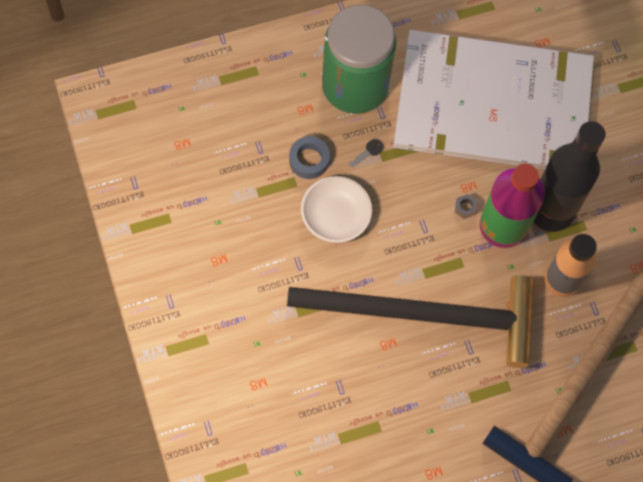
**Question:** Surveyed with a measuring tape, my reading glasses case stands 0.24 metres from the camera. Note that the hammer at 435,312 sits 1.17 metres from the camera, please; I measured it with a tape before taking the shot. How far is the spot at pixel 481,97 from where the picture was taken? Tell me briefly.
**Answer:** The camera is separated from the spot at pixel 481,97 by 1.25 metres.

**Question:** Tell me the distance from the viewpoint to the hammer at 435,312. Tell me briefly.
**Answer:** The z-distance from the camera to the hammer at 435,312 is 1.17 metres.

